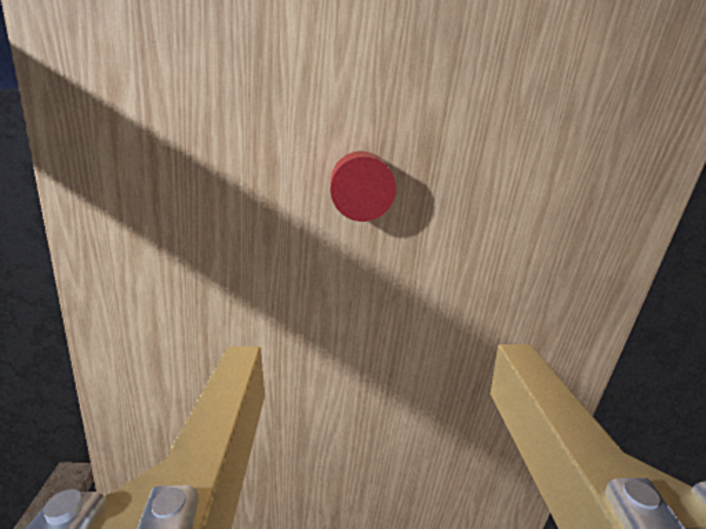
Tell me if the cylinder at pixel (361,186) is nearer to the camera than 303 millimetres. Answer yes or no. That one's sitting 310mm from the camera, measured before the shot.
no
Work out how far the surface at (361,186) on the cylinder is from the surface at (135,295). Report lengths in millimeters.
220 millimetres
